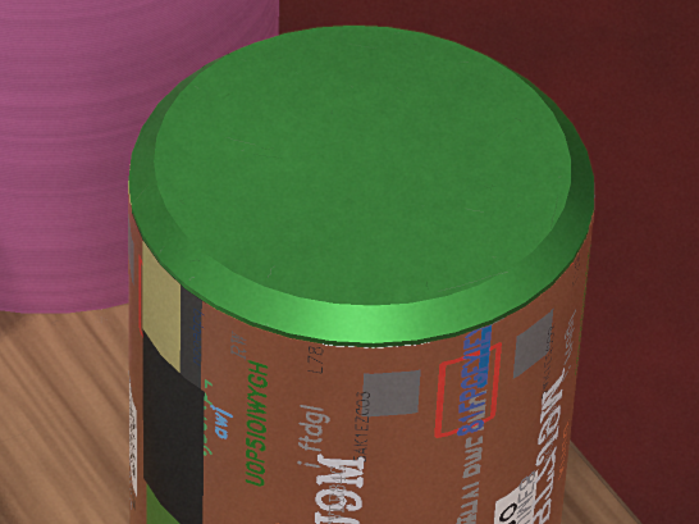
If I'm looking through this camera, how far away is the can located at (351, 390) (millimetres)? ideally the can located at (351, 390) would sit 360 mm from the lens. 606
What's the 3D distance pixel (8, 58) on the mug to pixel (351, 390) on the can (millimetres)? 132
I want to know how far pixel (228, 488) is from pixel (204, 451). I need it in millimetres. 7
